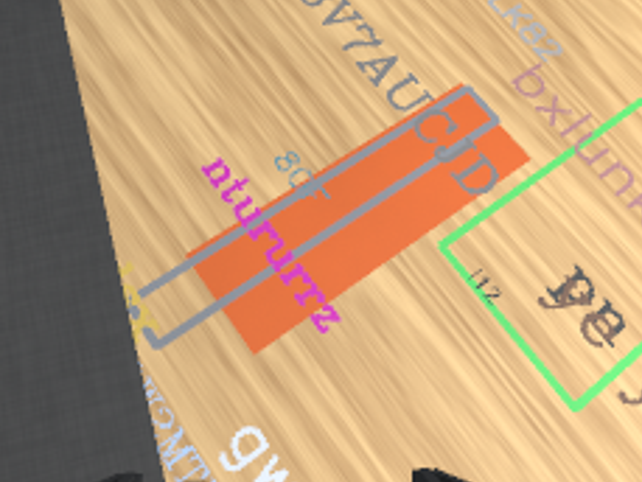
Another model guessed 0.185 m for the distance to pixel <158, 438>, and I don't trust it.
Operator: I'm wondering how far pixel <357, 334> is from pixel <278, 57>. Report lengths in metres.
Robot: 0.102
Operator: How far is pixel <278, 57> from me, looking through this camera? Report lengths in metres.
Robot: 0.266
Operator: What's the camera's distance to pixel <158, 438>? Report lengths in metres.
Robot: 0.216
